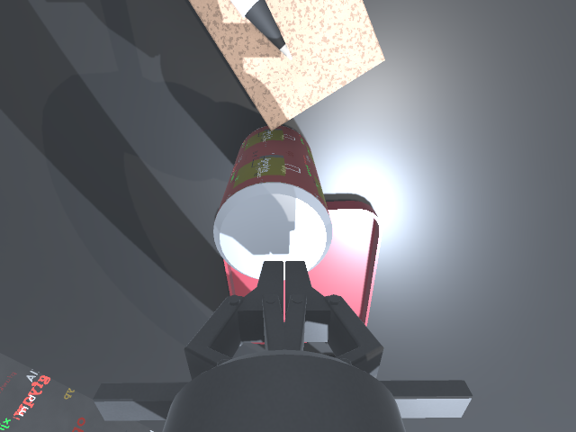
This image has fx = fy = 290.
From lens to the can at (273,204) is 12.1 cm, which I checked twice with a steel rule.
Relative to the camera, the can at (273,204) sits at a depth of 12.1 cm.
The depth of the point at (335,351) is 10 cm.
